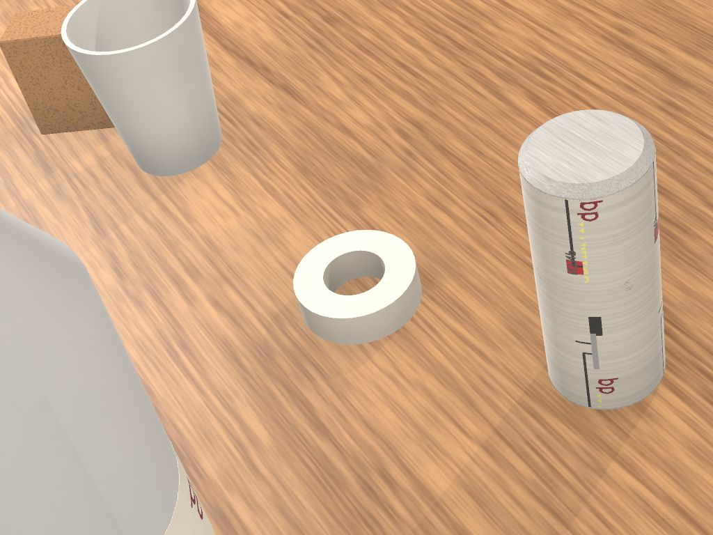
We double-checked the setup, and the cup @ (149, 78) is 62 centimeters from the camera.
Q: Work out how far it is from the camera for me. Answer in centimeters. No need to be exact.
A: 62
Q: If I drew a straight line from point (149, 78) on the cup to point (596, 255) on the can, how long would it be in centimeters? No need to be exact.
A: 28
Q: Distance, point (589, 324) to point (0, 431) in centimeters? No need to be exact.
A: 25
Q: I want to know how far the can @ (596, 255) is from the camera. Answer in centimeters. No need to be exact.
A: 44
